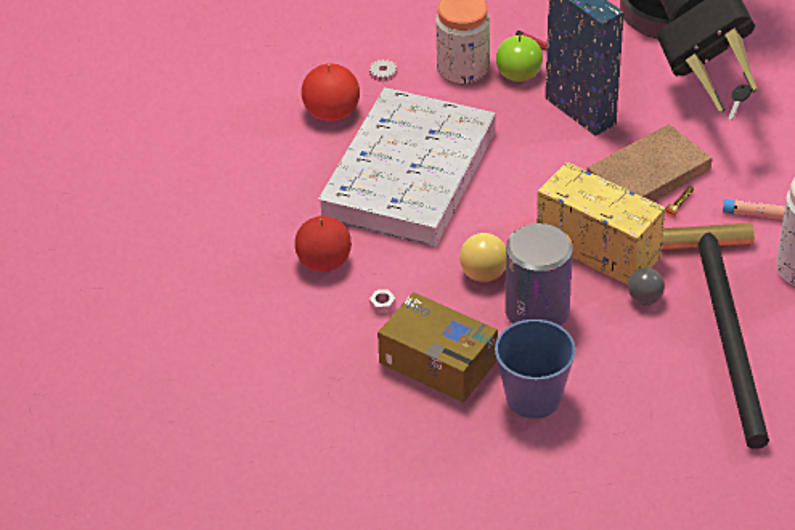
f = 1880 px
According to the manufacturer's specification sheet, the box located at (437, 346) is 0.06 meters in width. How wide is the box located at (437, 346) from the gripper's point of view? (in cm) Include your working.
Real span = 6.0 cm (from the question)
No estimate is needed, so the answer is 6.0 cm.
